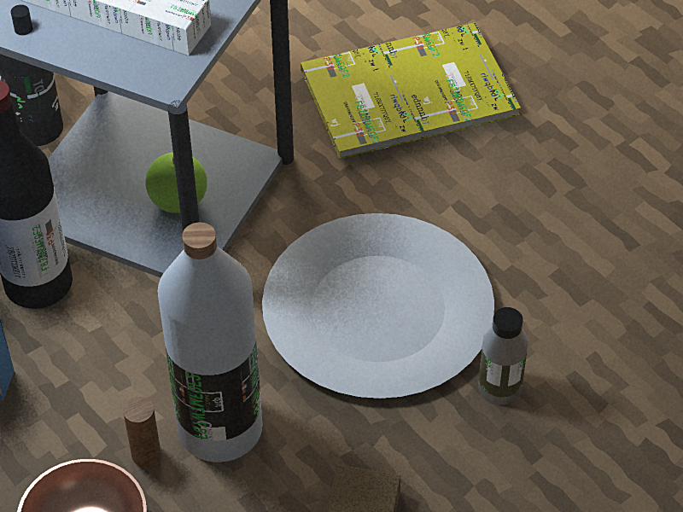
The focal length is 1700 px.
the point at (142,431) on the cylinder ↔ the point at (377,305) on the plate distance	0.32 m
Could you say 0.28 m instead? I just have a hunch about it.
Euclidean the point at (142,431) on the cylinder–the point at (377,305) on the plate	0.32 m
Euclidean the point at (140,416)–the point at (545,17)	0.8 m
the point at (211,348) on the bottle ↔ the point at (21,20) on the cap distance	0.39 m
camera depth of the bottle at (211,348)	1.59 m
